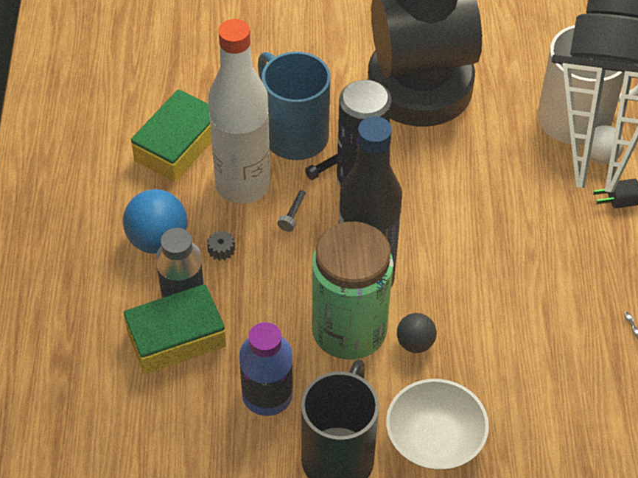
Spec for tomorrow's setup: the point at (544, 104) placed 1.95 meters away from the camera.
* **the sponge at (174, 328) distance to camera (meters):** 1.36
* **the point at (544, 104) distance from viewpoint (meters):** 1.54
